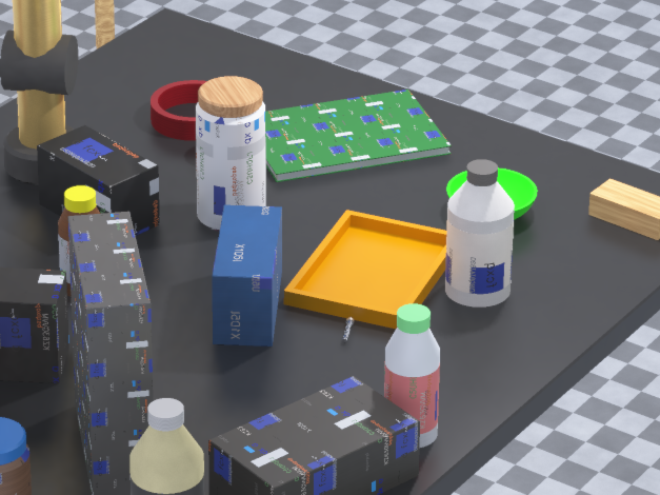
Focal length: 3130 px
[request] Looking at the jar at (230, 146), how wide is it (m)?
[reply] 0.07 m
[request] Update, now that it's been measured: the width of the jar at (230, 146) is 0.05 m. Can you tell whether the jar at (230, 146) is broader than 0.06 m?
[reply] no
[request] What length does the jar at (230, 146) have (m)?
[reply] 0.09 m
